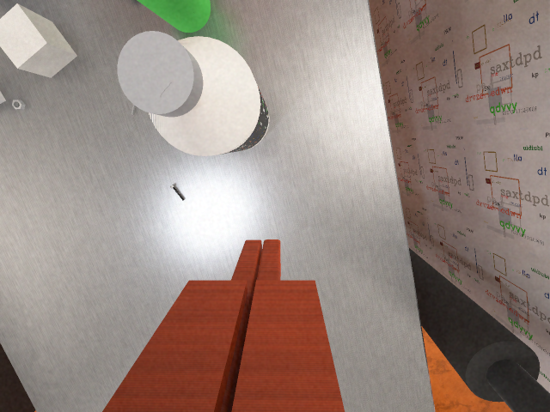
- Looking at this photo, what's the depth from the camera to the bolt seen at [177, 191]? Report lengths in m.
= 0.326
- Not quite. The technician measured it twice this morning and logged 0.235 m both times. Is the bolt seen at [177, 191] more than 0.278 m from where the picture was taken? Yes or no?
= No.
